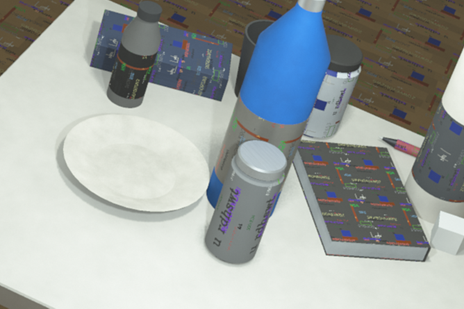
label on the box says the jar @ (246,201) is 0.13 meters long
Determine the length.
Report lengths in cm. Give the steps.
True size ≈ 13.0 cm (given)
Answer: 13.0 cm
